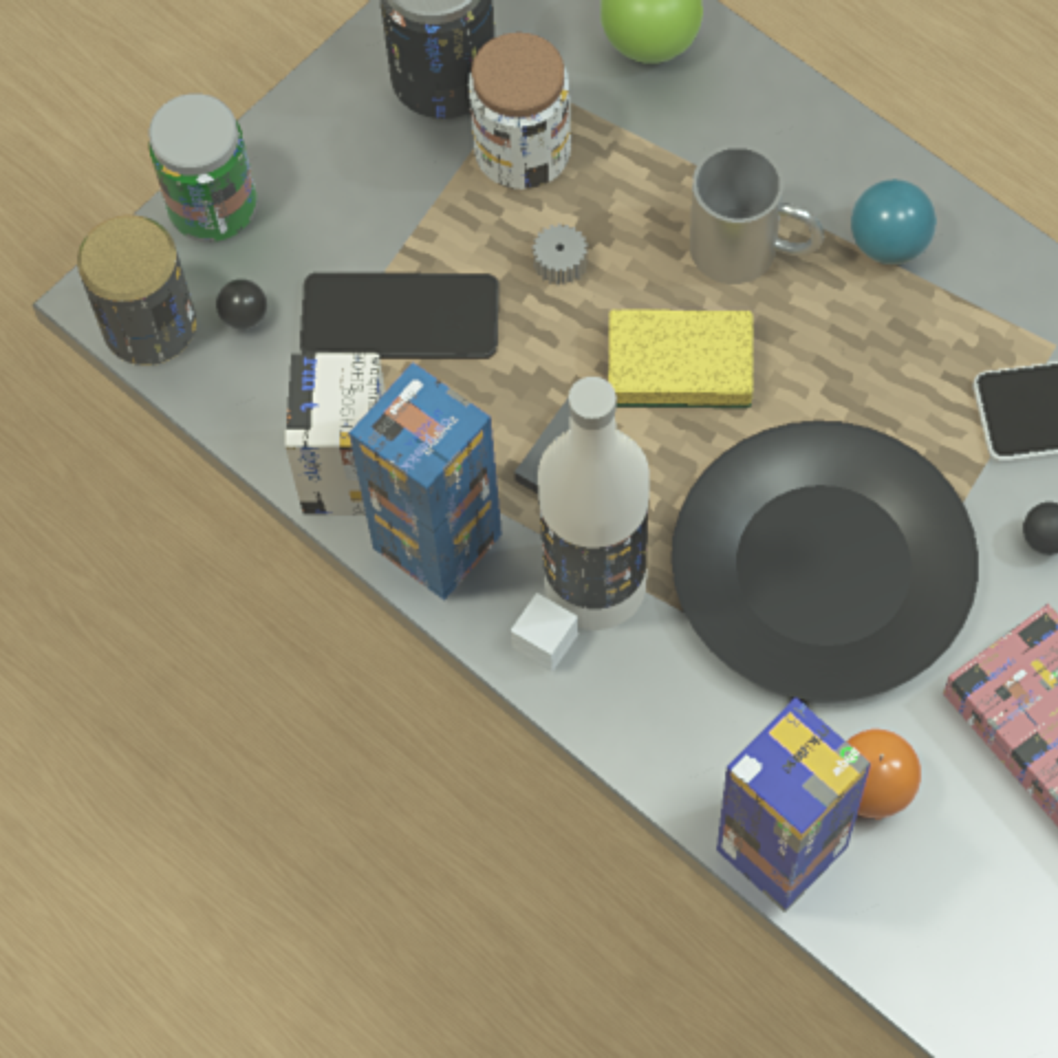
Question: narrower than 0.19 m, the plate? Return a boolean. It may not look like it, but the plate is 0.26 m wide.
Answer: False

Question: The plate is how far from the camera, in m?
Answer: 2.22 m

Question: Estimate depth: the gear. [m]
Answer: 2.32 m

